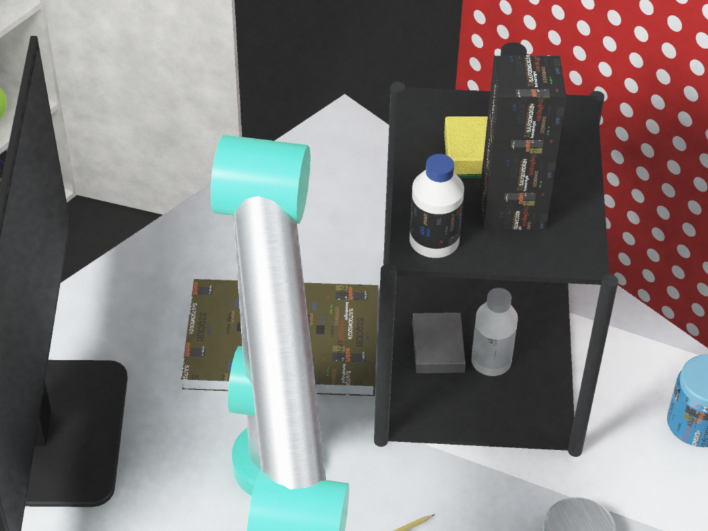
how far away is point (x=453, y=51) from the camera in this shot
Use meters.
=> 3.57m
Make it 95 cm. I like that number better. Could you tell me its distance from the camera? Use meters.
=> 3.57m
